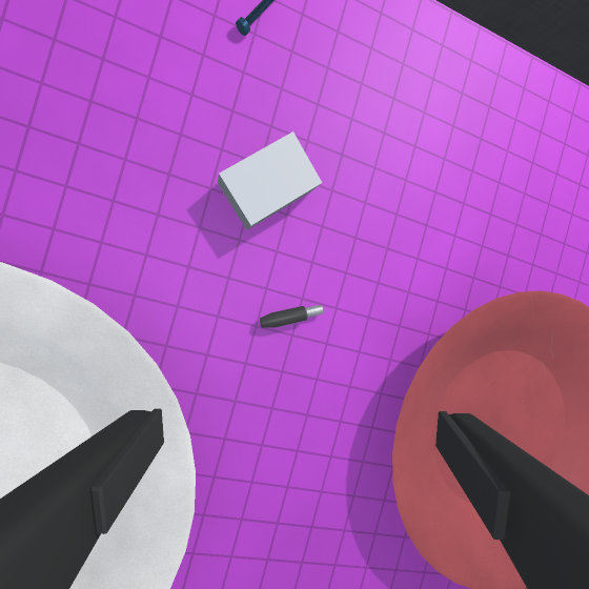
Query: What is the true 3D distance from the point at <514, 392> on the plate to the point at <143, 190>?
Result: Roughly 10.3 inches.
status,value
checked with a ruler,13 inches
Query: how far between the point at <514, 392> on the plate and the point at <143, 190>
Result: 13 inches.
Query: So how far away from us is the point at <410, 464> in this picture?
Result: Roughly 10.3 inches.
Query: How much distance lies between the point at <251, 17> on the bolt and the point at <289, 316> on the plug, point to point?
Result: Roughly 7.8 inches.
